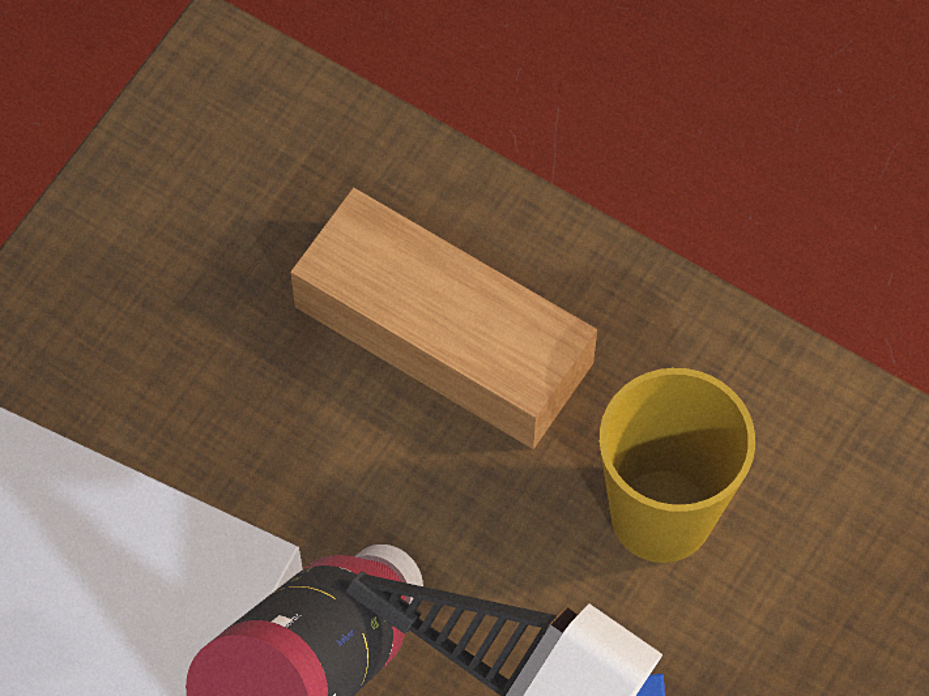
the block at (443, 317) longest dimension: 5.4 in.
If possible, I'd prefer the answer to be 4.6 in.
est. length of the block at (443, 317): 5.4 in.
